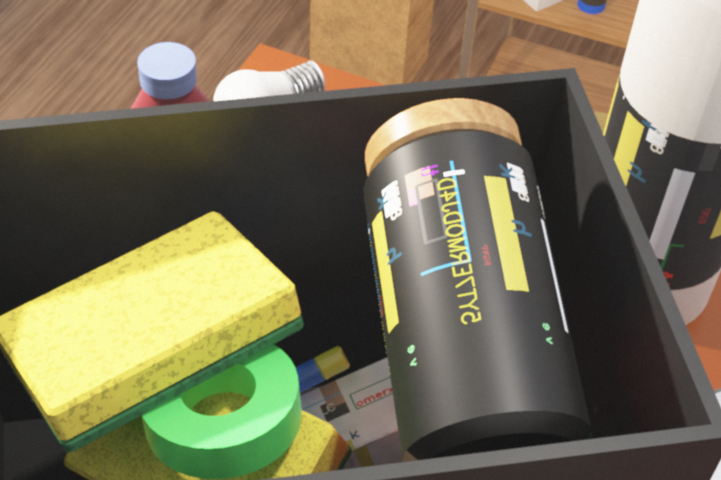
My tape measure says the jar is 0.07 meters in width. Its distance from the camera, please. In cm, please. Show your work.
Real size ≈ 7.0 cm (as stated)
Edge pixels: (377, 289), (554, 263)
Size in pixels = sqrt((554 - 377)^2 + (289 - 263)^2) = 179 px
Focal length ≈ 1220 px
Distance = focal length * real size / size in pixels = 1220 * 7.0 / 179 = 47.7 cm
